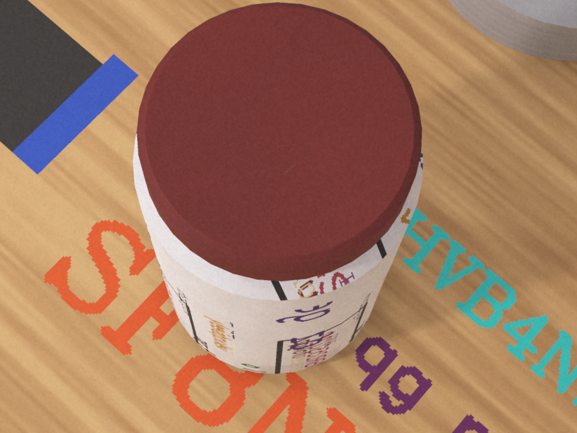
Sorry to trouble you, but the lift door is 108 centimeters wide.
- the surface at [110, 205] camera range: 37 centimeters
